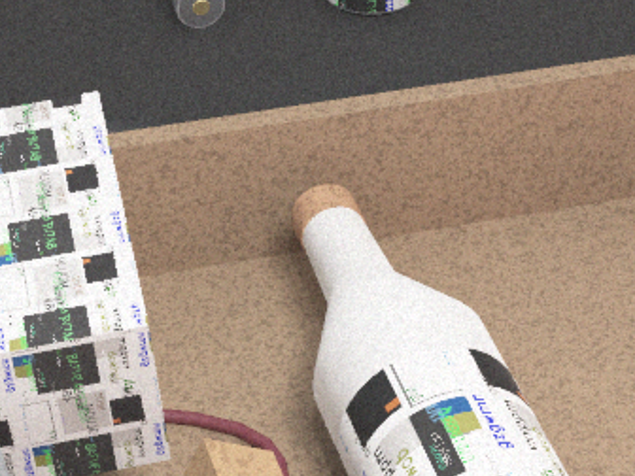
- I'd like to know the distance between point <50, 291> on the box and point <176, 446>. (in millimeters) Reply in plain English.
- roughly 145 mm
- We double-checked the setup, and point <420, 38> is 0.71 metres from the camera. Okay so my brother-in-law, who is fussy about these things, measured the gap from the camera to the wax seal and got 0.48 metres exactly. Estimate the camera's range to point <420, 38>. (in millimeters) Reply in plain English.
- 710 mm, as you mentioned.
